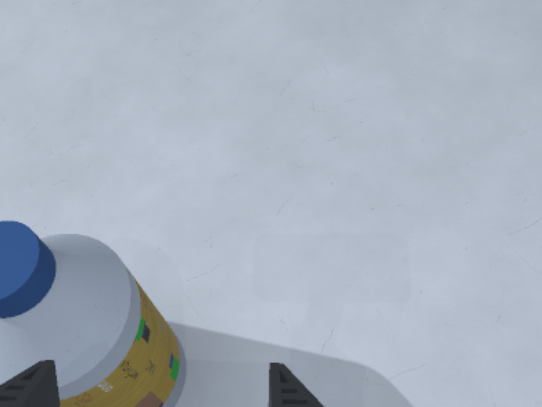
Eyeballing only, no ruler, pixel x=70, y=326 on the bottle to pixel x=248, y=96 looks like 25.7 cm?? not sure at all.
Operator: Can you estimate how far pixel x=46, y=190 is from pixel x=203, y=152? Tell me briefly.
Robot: 10.3 cm
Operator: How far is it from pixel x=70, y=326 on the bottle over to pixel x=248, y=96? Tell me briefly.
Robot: 23 cm
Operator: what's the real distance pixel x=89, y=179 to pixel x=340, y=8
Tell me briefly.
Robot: approx 21.5 cm
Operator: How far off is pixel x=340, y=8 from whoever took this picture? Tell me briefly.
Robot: Around 42.5 cm.
